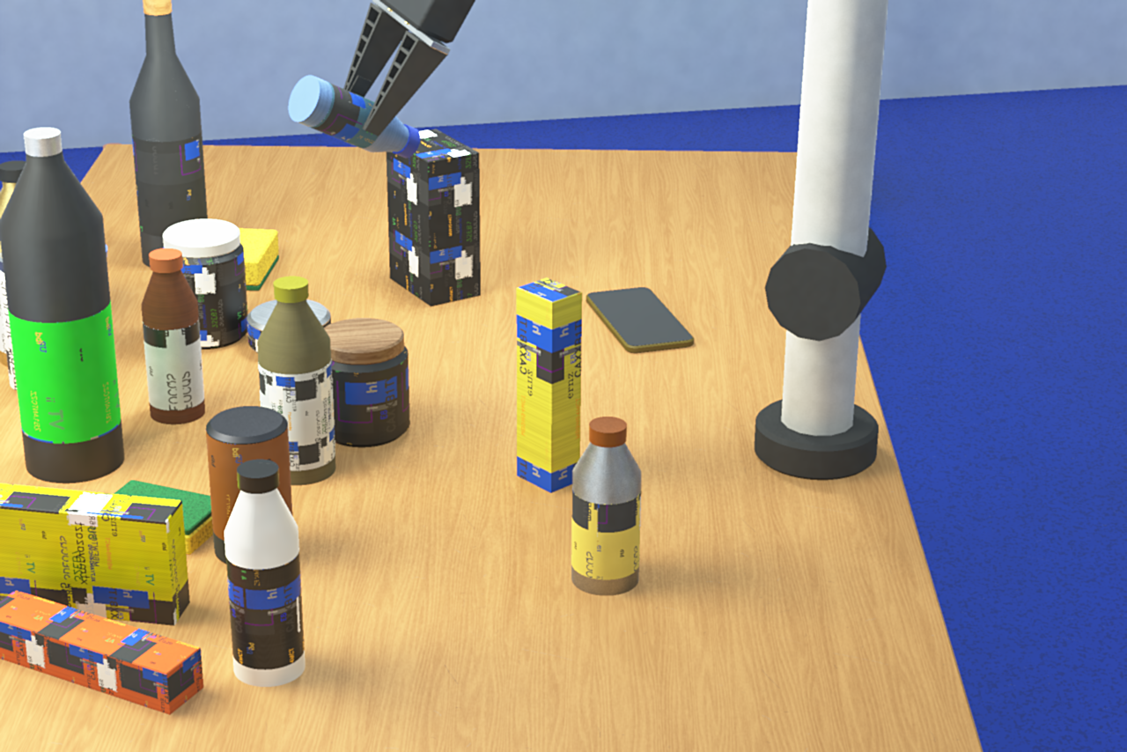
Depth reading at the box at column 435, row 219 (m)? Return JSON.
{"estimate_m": 2.17}
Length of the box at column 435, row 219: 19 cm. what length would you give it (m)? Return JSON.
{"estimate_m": 0.19}
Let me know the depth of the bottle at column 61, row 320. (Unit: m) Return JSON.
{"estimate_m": 1.78}
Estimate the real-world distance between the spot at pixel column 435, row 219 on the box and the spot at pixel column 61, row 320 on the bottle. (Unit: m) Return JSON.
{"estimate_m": 0.52}
